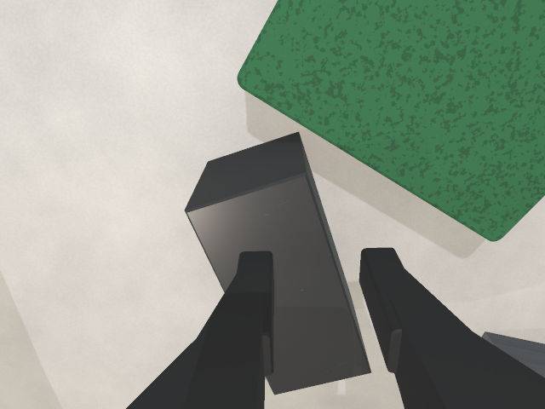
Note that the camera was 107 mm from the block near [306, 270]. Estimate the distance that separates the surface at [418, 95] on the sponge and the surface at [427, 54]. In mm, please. I get 10 mm.
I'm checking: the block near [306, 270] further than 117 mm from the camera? no
